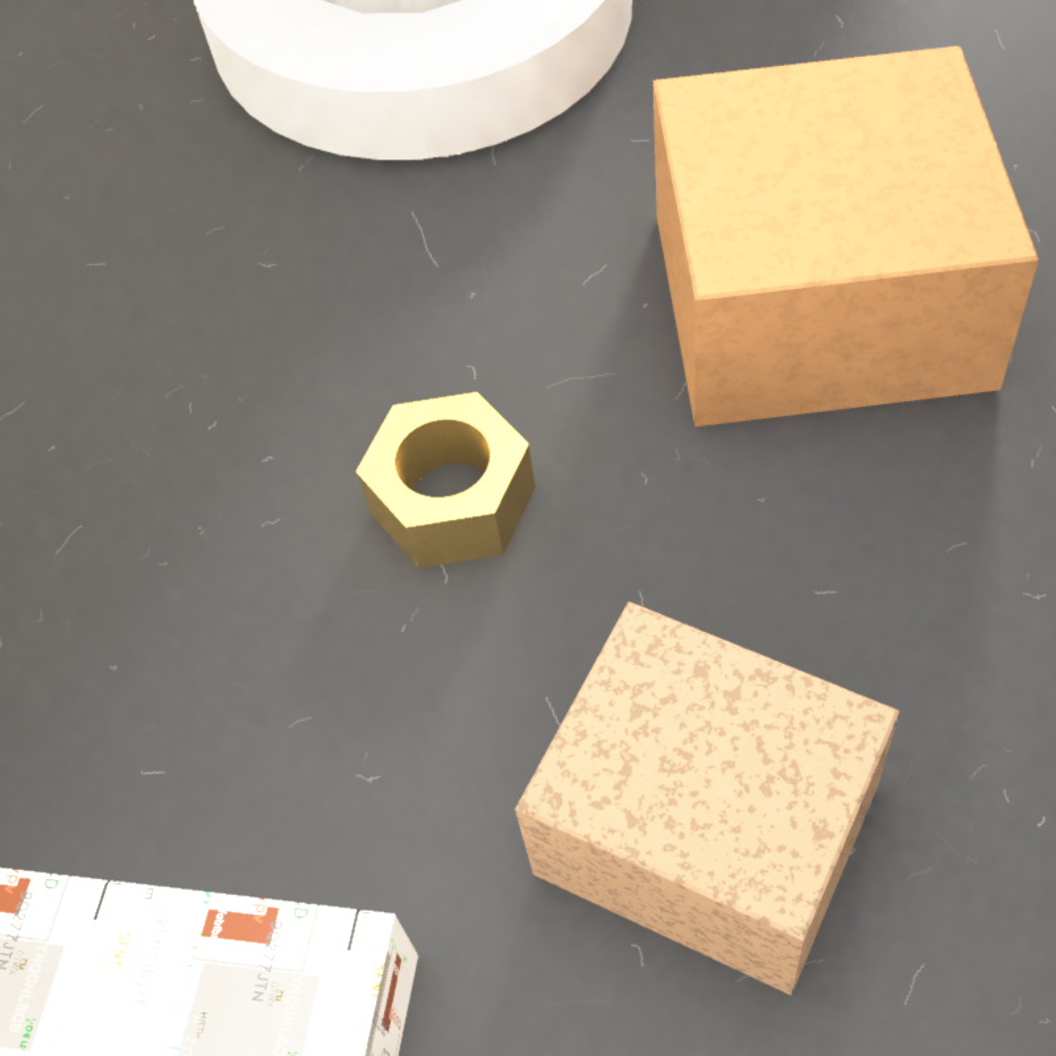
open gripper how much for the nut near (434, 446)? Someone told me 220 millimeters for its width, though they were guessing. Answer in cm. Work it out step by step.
Depth ≈ 36.7 cm
Endpoints: (364, 493), (531, 466)
Size in pixels = √((531 − 364)² + (493 − 466)²) = 169 px
Focal length ≈ 1440 px
Physical size = depth × size in pixels ÷ focal length = 36.7 × 169 ÷ 1440 = 4.3 cm
